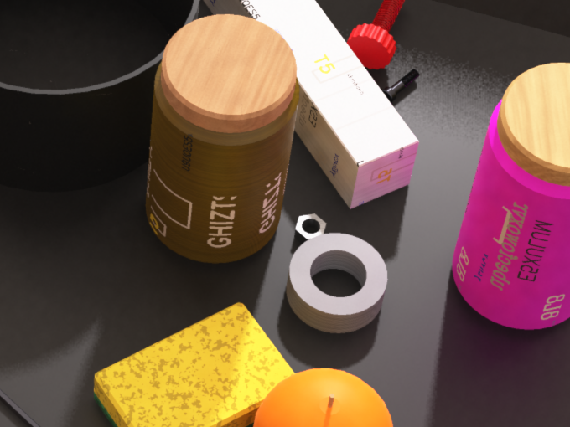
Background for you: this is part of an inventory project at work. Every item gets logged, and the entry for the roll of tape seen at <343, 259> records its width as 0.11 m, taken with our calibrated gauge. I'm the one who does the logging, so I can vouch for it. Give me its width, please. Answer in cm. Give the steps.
True size: about 11.0 cm (as stated)
So the width is 11.0 cm.
